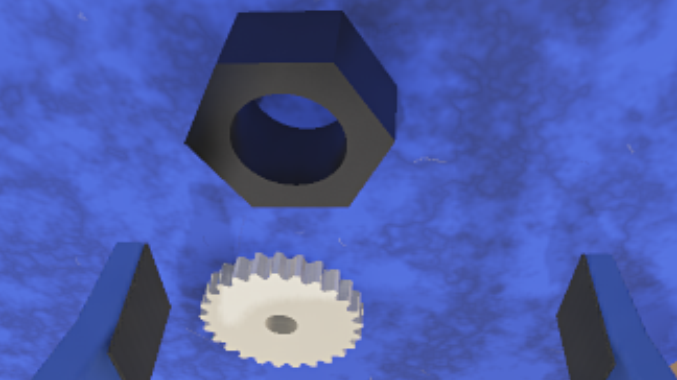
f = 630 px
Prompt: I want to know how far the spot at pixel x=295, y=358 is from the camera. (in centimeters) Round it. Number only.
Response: 21

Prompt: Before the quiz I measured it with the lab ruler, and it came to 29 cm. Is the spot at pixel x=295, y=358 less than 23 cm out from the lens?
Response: no

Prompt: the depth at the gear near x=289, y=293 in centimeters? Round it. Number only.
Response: 26

